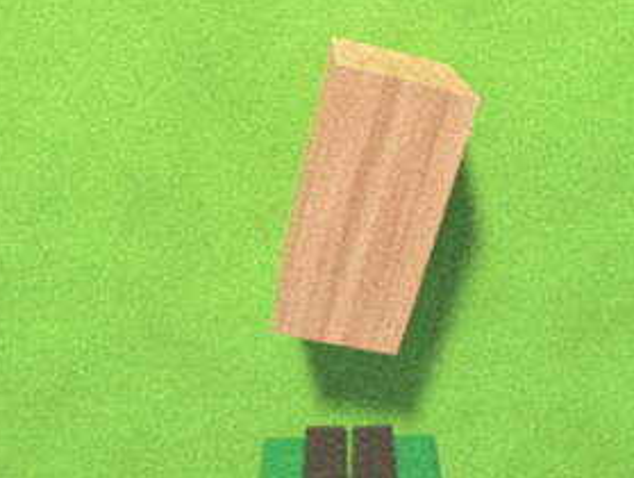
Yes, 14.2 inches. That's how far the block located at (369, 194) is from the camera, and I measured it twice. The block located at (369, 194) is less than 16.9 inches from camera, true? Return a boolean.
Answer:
True
